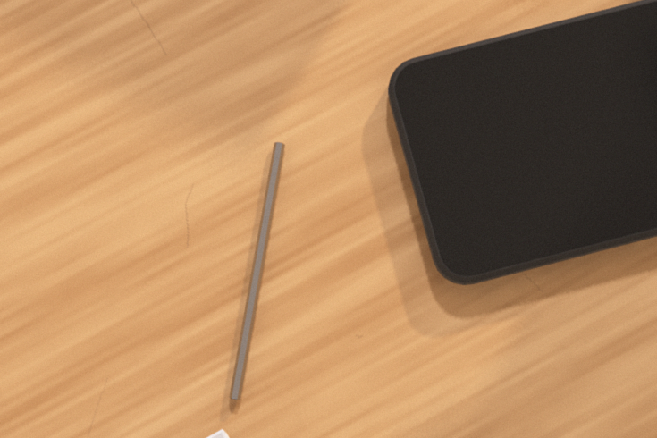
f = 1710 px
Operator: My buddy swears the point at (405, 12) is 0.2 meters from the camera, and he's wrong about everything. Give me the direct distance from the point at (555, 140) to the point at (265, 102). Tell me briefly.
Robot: They're about 0.094 meters apart.
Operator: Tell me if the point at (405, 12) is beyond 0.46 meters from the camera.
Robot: yep
